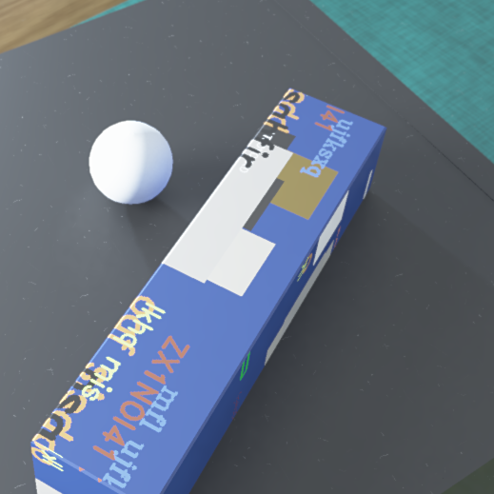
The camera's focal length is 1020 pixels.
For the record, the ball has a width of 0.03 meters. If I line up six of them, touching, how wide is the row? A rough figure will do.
0.18 meters

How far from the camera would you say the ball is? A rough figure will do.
0.37 meters

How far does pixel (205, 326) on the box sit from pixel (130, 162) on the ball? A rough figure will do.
0.08 meters

